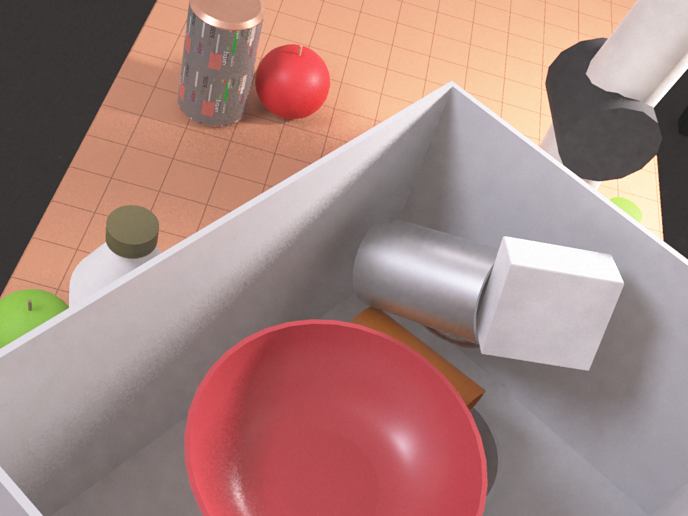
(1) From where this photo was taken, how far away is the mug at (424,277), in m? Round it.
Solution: 0.63
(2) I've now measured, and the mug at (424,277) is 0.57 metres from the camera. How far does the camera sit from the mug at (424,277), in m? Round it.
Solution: 0.57
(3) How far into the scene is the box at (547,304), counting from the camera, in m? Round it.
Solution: 0.53
